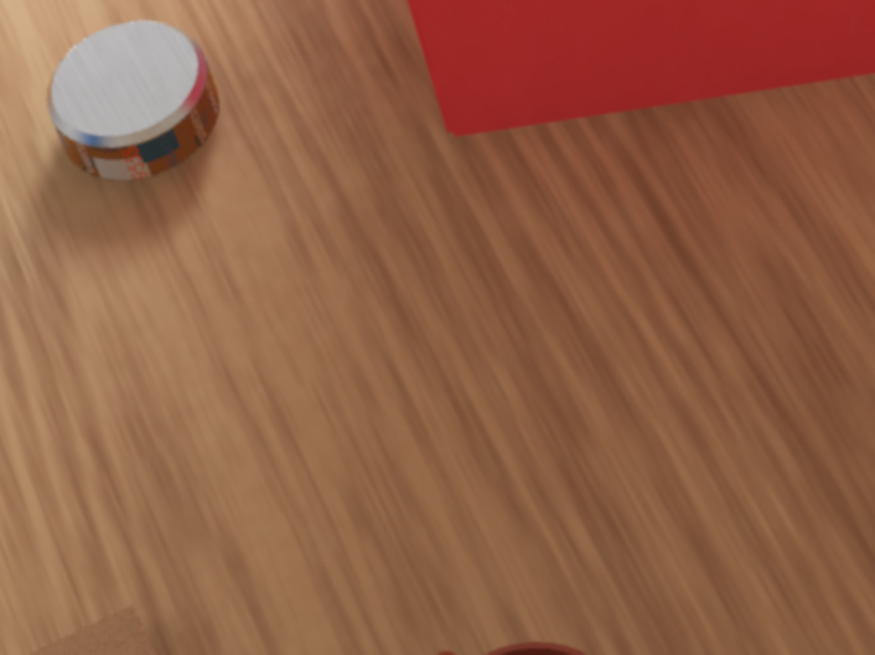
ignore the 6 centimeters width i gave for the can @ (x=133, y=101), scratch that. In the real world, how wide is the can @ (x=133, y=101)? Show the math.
Depth ≈ 192.4 cm
Edges: (58, 131), (209, 70)
Size in pixels = √((209 − 58)² + (131 − 70)²) = 163 px
Focal length ≈ 3790 px
Real size = depth × size in pixels / focal length = 192.4 × 163 / 3790 = 8.3 cm
